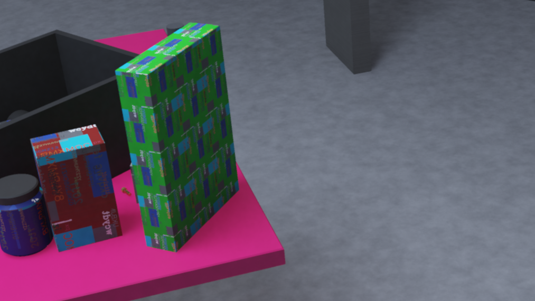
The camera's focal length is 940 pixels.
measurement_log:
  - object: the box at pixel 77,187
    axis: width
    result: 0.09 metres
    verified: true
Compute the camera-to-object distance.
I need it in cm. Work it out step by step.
Actual size = 9.0 cm (from the question)
Opposite edges: (43, 195), (111, 179)
Size in pixels = sqrt((111 - 43)^2 + (195 - 179)^2) = 70 px
Distance = focal length * actual size / size in pixels = 940 * 9.0 / 70 = 120.9 cm
